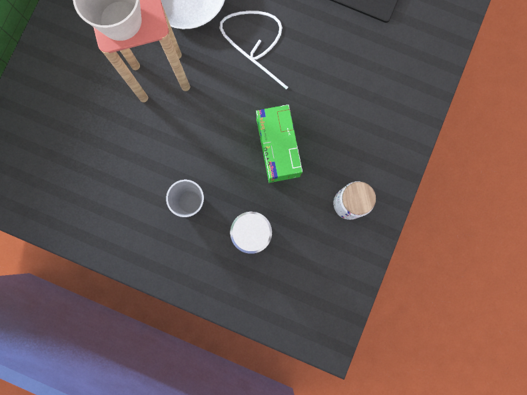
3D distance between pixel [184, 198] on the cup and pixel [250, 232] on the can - 18.2 centimeters
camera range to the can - 109.5 centimeters
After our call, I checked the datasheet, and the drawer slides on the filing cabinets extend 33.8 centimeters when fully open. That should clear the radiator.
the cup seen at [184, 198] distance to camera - 121 centimeters
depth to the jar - 108.7 centimeters
